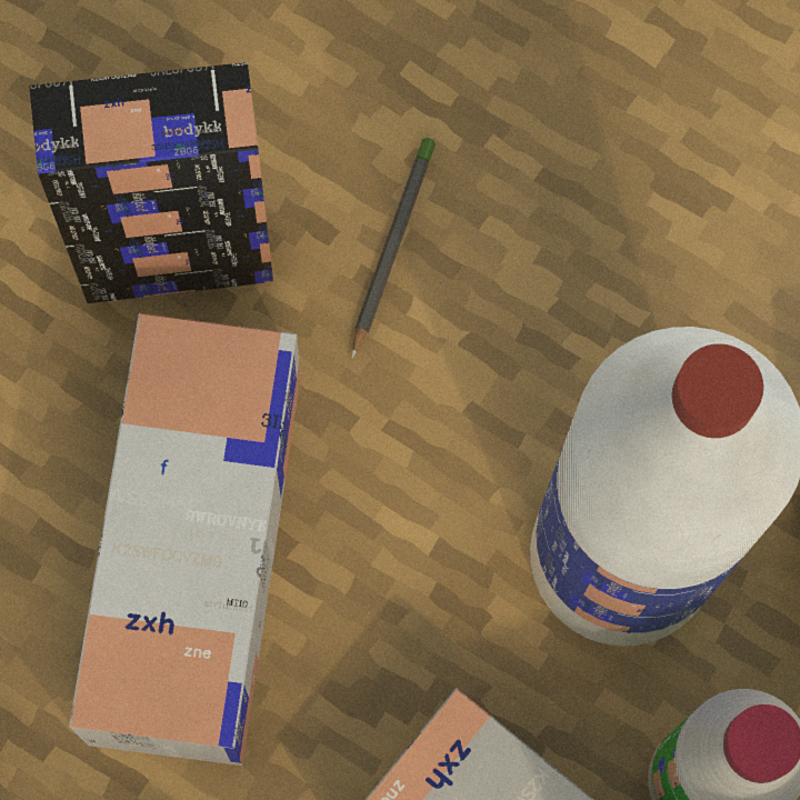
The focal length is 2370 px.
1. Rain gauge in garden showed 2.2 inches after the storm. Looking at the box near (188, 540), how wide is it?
2.9 inches
